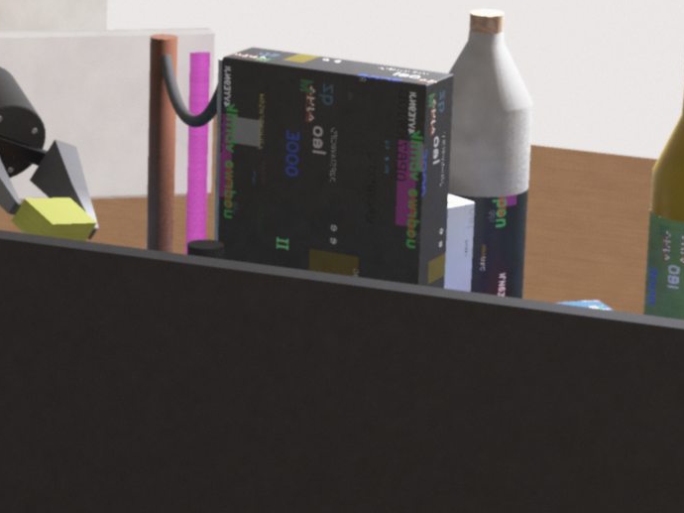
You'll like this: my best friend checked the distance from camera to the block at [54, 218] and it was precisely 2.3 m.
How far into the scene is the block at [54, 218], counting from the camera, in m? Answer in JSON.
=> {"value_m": 2.3}
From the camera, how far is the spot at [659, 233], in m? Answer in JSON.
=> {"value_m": 2.72}
